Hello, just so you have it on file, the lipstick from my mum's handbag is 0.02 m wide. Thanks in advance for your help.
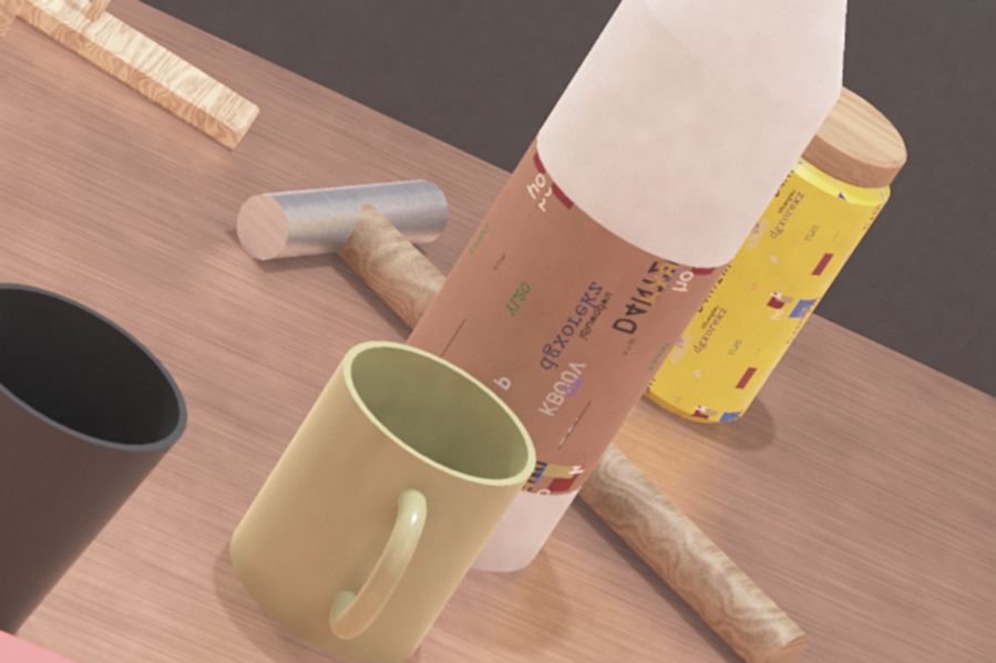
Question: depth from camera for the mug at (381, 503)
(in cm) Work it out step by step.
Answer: Actual size ≈ 7.9 cm
Endpoints: (291, 444), (471, 562)
Size in pixels = √((471 - 291)² + (562 - 444)²) = 215 px
Focal length ≈ 5330 px
Distance from the camera = focal length × actual size / size in pixels = 5330 × 7.9 / 215 = 195.8 cm
